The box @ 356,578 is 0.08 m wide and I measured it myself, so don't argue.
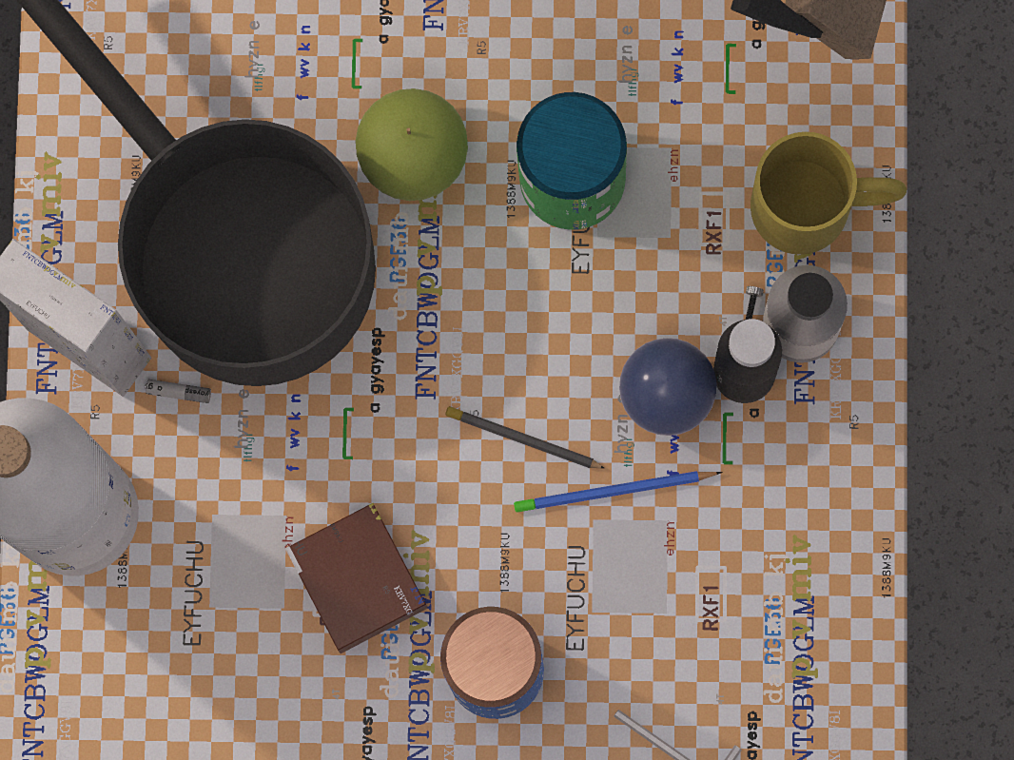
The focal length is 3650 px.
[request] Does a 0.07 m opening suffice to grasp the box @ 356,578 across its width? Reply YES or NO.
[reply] NO
